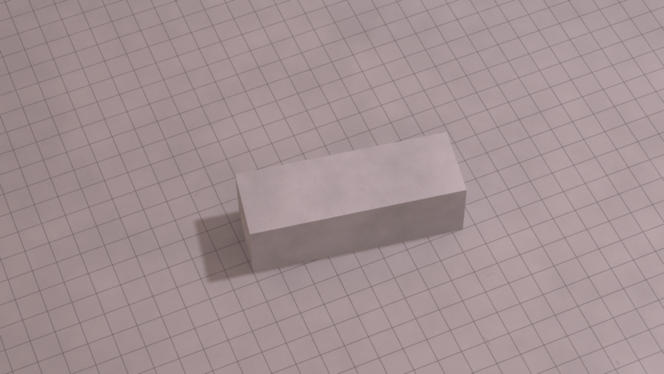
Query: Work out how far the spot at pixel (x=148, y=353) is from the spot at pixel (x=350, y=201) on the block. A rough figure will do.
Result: 16 cm.
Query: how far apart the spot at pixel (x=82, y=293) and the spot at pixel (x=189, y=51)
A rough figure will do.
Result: 21 cm.
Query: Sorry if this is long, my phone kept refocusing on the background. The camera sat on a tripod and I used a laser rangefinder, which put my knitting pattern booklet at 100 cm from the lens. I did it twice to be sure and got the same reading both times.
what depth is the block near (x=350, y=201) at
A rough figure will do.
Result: 104 cm.
